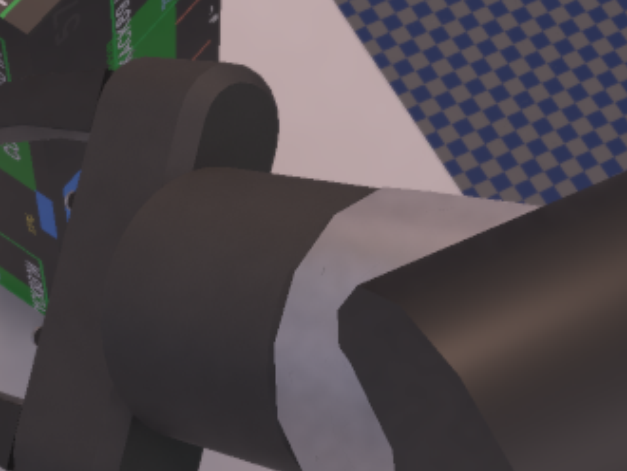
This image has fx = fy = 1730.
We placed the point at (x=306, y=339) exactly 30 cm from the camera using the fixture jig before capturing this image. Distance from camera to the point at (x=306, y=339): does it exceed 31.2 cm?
No
